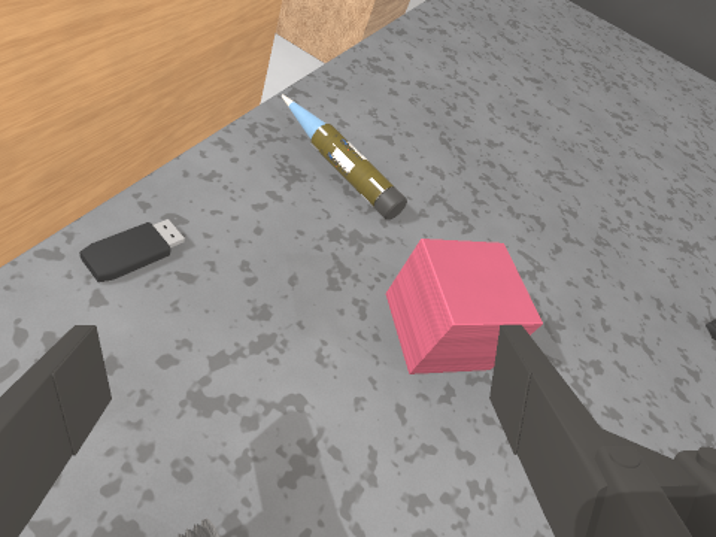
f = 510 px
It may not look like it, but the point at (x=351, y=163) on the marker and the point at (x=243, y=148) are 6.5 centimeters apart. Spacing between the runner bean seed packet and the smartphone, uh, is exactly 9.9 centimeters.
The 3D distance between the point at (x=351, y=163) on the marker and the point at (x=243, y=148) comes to 6.5 centimeters.
